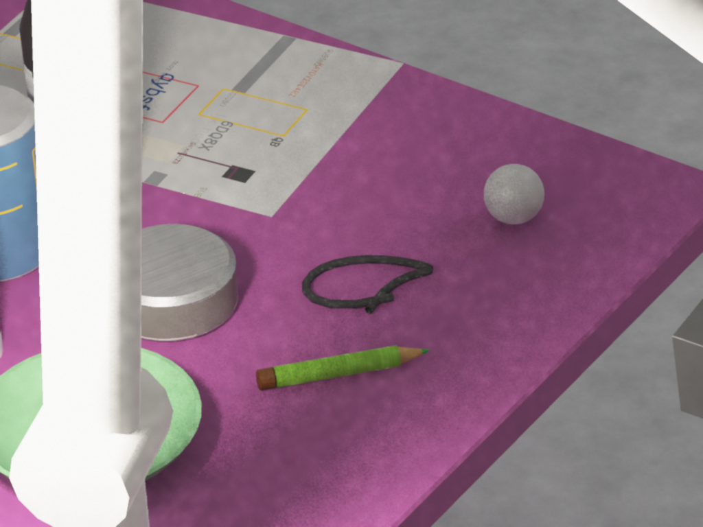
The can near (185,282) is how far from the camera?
about 1432 mm
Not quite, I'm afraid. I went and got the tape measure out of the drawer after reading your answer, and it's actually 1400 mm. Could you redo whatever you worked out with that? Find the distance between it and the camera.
1400 mm
